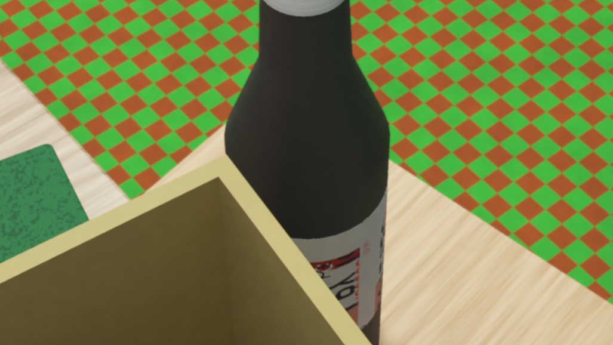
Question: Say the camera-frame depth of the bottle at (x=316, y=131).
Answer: 484 millimetres

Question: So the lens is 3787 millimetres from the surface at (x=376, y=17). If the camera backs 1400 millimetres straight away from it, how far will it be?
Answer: 5187 millimetres

